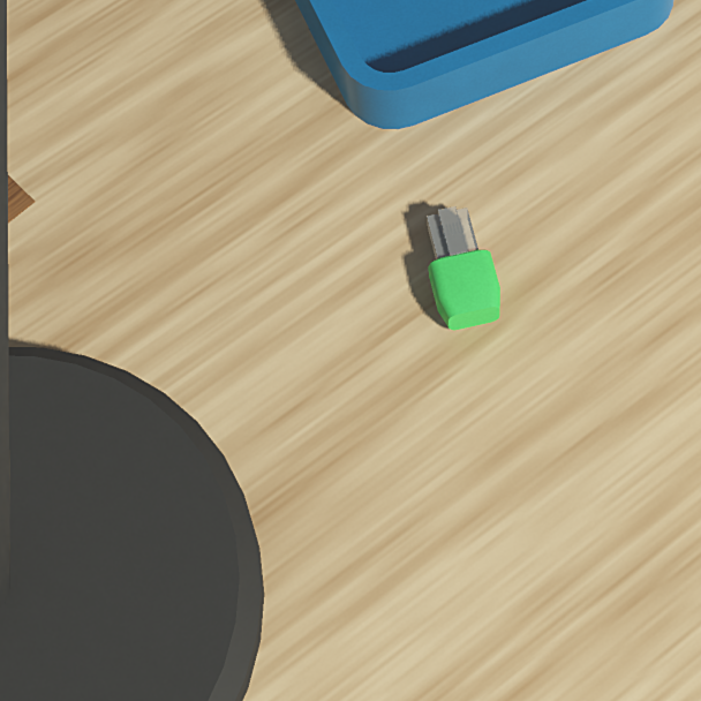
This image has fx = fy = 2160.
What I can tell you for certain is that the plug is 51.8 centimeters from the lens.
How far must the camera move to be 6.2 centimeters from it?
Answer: 45.6 centimeters.
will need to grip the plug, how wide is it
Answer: 1.6 centimeters.
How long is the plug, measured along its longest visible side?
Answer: 3 centimeters.
